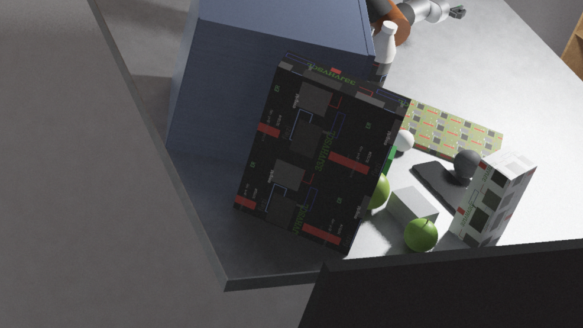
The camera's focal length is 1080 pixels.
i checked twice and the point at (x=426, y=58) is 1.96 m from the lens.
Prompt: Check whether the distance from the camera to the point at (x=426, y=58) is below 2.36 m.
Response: yes

